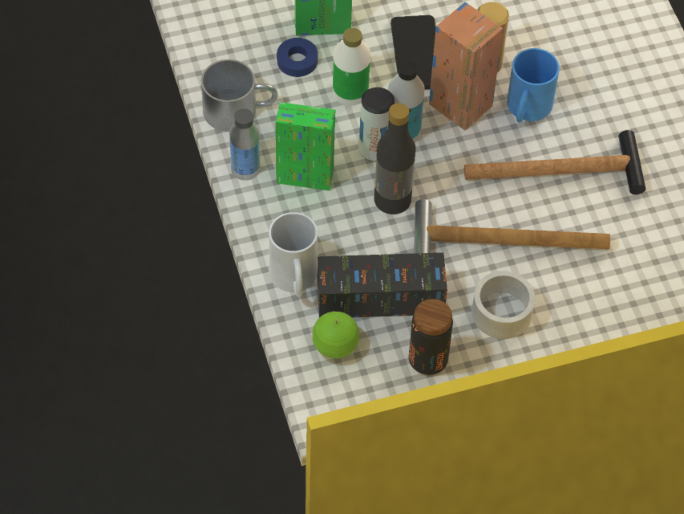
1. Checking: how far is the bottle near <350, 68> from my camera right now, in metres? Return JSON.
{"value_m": 3.22}
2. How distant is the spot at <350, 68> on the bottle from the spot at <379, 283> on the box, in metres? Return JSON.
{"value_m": 0.4}
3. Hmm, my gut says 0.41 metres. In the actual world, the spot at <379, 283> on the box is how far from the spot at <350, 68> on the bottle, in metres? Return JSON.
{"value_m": 0.4}
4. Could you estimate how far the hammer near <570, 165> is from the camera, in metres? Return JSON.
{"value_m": 3.21}
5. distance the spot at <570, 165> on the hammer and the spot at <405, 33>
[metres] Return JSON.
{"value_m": 0.39}
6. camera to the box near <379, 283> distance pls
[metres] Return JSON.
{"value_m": 3.03}
